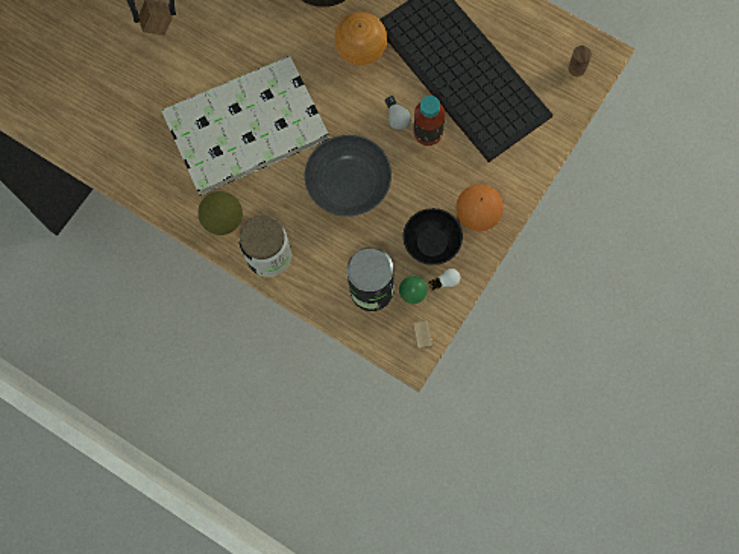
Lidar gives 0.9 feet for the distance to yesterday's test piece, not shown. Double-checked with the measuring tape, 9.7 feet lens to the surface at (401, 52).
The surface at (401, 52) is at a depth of 9.7 feet.
